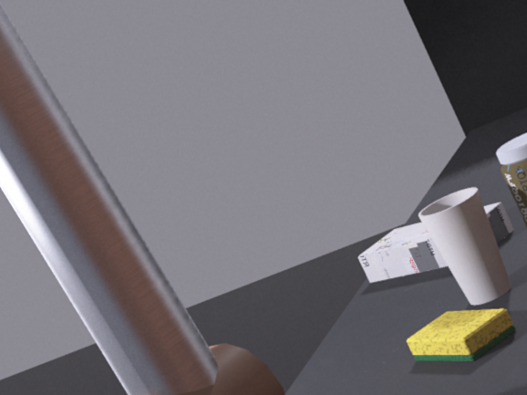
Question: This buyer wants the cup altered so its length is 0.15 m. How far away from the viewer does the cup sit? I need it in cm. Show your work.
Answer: Actual size ~ 12.4 cm
Edge pixels: (445, 196), (495, 297)
Apparent size = sqrt((495 - 445)**2 + (297 - 196)**2) = 113 px
Focal length ~ 1290 px
Distance = focal length * actual size / apparent size = 1290 * 12.4 / 113 = 141.6 cm
